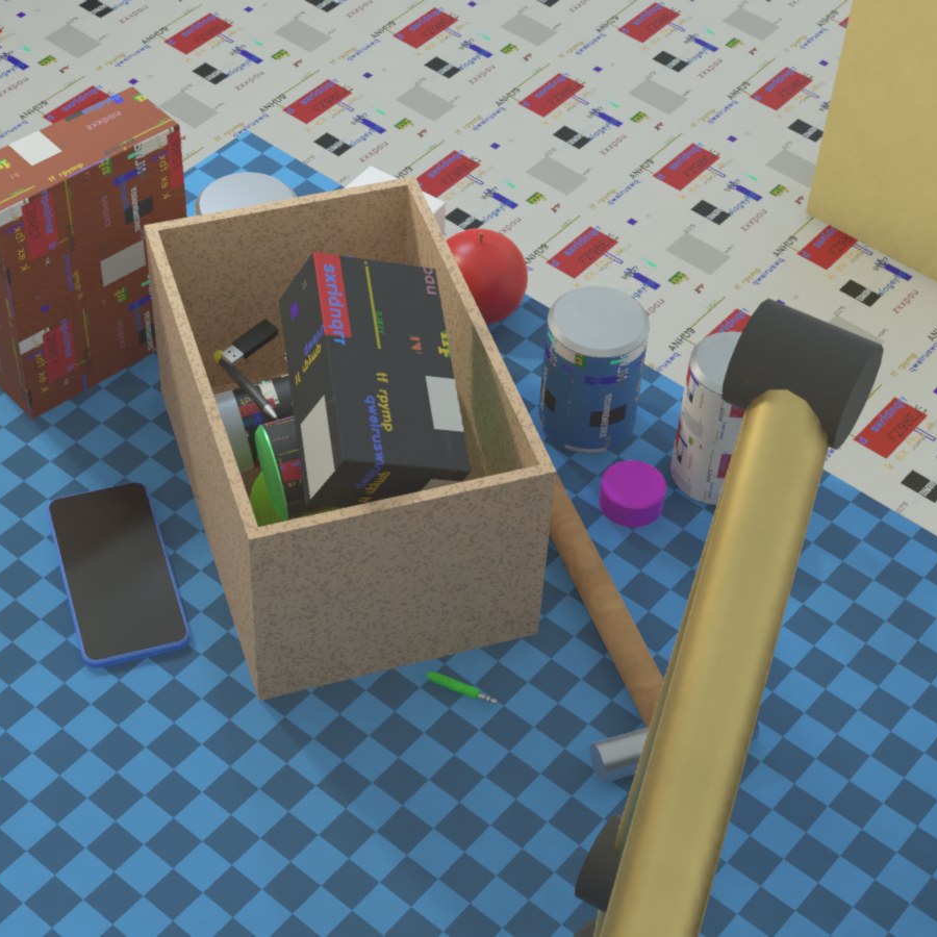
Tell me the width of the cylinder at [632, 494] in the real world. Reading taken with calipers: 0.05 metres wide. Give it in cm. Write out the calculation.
Physical size = 5.0 cm, as given
There's nothing to calculate: the width is 5.0 cm.
